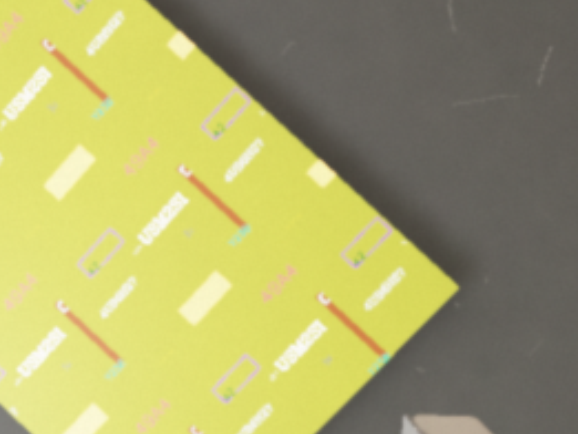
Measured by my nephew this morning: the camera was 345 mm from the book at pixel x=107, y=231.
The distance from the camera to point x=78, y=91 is 344 mm.
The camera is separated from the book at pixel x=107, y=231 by 345 mm.
